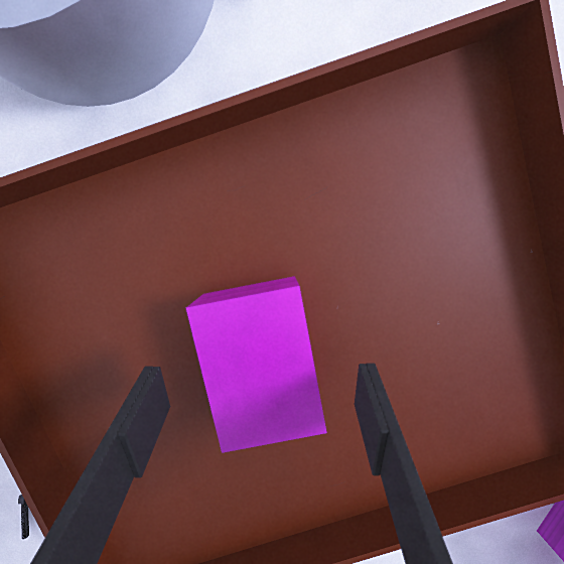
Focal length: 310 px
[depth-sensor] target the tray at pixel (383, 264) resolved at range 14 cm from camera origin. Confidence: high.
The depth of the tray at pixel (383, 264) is 14 cm.
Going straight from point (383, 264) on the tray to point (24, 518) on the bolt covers 21.8 cm.
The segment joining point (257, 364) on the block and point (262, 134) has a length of 9.5 cm.
